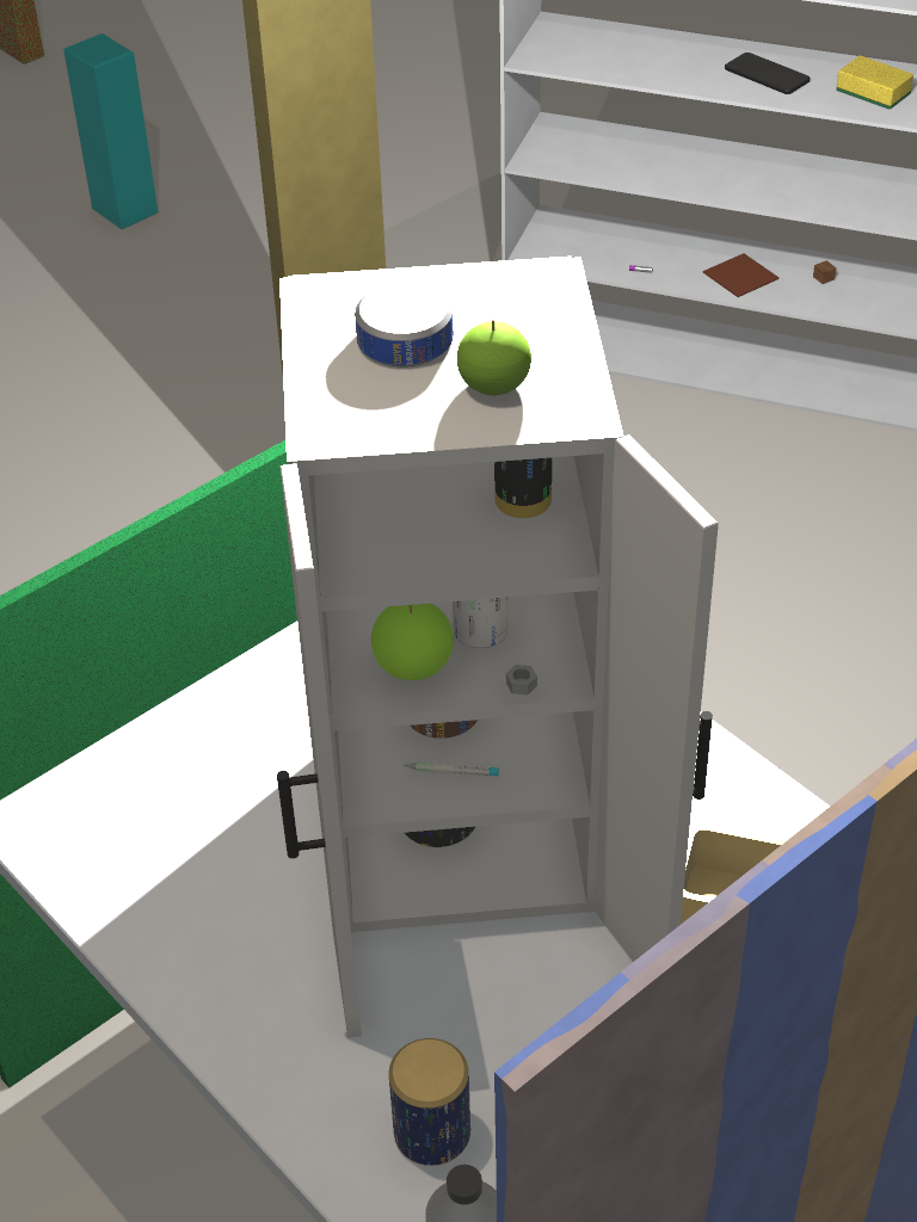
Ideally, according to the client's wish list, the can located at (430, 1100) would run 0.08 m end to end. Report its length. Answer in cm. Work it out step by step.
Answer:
Depth ~ 180.2 cm
Edge pixels: (427, 1038), (432, 1165)
Apparent size = sqrt((432 - 427)**2 + (1165 - 1038)**2) = 127 px
Focal length ~ 1920 px
Actual size = depth * apparent size / focal length = 180.2 * 127 / 1920 = 11.9 cm
